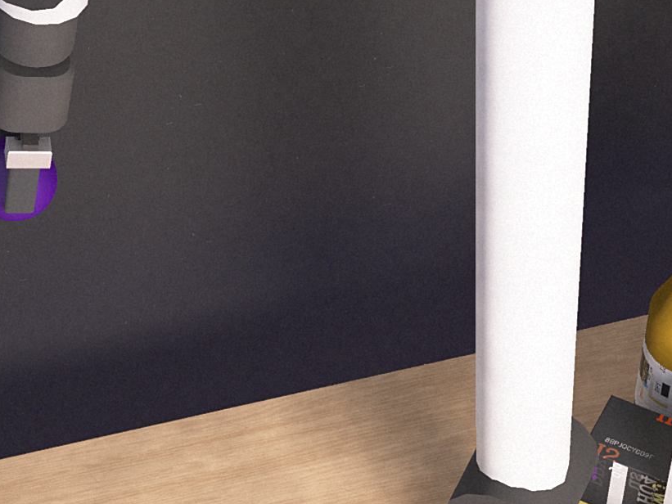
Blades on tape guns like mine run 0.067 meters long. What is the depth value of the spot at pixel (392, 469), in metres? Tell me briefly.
1.7 meters or so.
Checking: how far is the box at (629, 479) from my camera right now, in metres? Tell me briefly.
1.55 meters from the camera.
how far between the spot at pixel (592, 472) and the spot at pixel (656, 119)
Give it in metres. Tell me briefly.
roughly 0.47 meters
